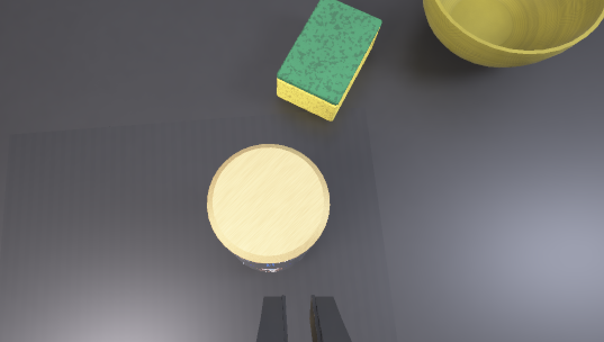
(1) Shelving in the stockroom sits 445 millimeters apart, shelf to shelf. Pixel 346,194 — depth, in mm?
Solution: Approximately 344 millimeters
